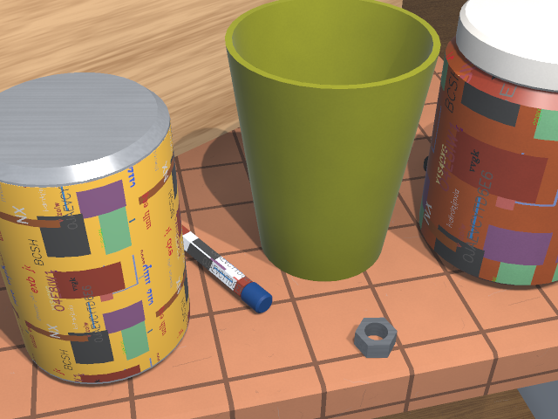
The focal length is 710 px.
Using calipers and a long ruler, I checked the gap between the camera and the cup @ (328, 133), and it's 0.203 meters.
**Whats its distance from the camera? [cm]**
20.3 centimetres

